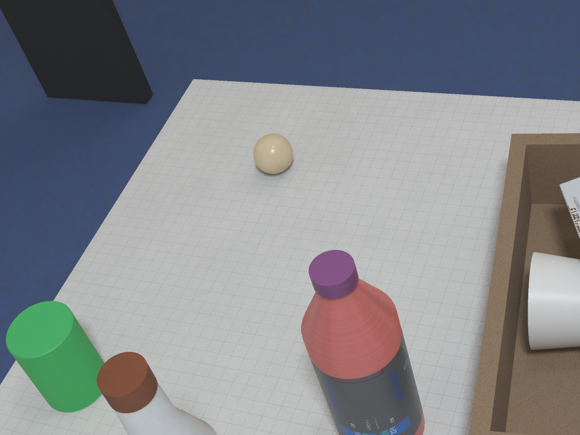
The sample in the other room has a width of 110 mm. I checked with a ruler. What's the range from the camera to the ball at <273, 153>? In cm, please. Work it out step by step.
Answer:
True size ≈ 3.9 cm
Edges: (253, 153), (293, 153)
Apparent size = 293 - 253 = 40 px
Focal length ≈ 980 px
Distance from the camera = focal length · true size / apparent size = 980 · 3.9 / 40 = 95.5 cm
